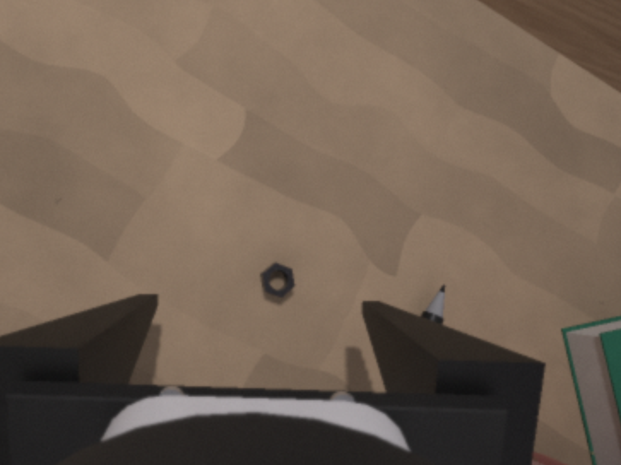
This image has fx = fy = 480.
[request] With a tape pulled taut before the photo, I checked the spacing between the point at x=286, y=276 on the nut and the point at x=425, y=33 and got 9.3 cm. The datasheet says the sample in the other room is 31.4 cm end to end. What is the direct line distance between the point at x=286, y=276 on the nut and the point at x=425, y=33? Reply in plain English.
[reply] No need to estimate: it's 9.3 cm.
